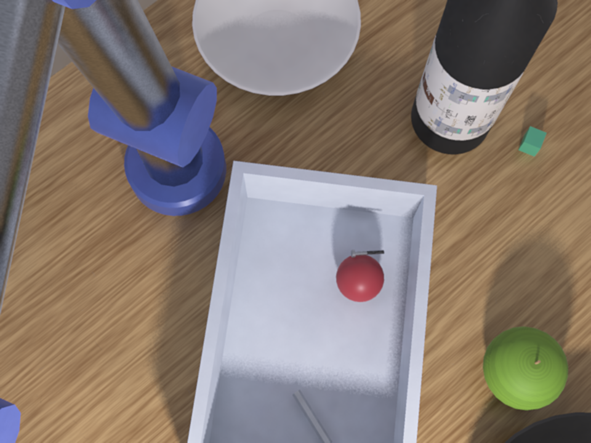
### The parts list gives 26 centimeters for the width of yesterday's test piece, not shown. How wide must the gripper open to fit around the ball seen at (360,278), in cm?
Approximately 4.6 centimeters.

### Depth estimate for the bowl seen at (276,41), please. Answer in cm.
Roughly 90.2 centimeters from the viewpoint.

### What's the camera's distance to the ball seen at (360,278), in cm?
About 77.3 centimeters from the camera.

